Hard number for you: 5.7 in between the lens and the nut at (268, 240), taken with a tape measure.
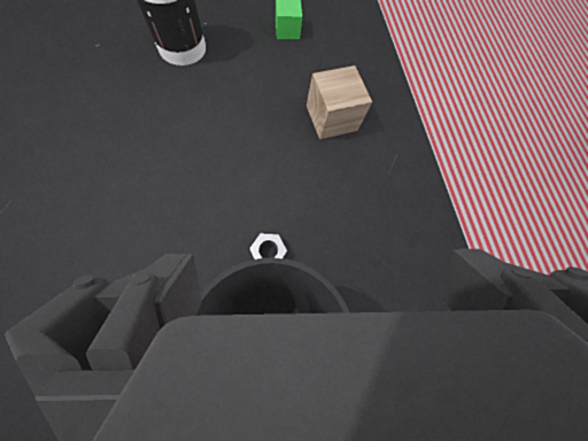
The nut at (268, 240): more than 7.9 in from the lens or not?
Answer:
No
